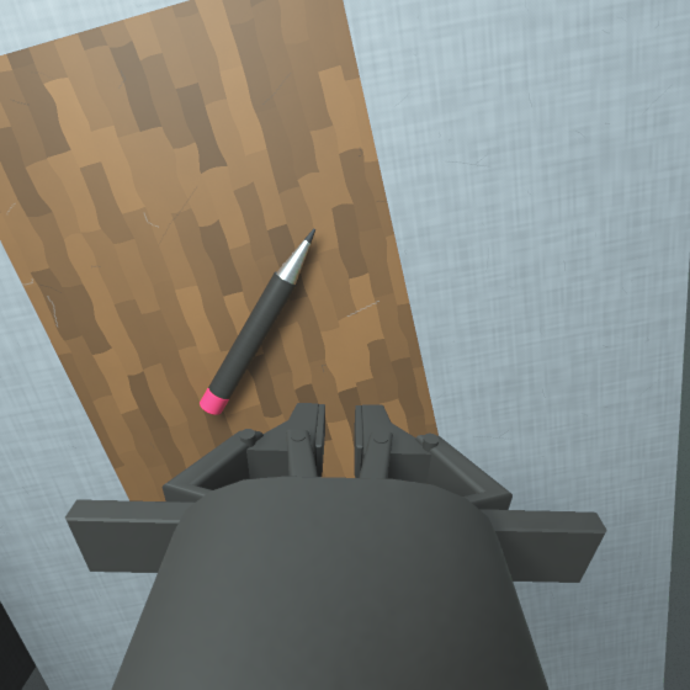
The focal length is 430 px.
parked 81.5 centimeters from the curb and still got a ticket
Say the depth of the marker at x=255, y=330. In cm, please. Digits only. 28.6
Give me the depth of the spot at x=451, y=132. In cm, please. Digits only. 27.2
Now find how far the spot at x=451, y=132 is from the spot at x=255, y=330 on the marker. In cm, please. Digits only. 17.8
